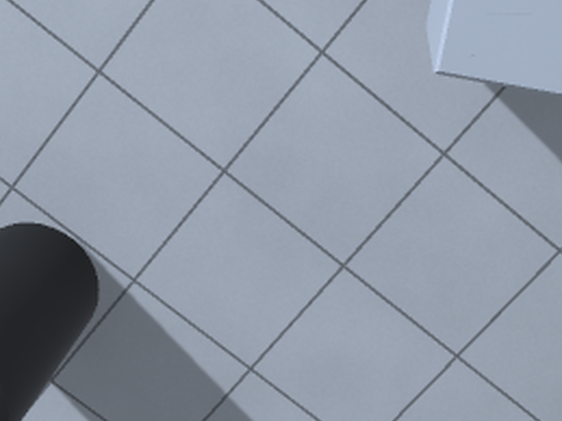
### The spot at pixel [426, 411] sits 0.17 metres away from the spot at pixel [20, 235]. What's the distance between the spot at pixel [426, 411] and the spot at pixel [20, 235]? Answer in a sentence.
I get 0.17 metres.

